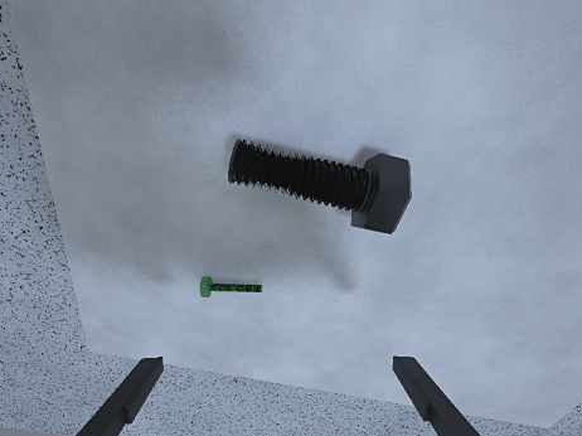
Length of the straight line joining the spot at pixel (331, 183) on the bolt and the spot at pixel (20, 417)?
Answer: 0.377 m
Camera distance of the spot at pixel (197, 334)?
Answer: 0.211 m
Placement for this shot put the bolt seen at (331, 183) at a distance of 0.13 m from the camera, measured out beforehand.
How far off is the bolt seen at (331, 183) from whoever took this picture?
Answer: 0.13 m
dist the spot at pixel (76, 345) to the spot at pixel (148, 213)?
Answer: 0.148 m
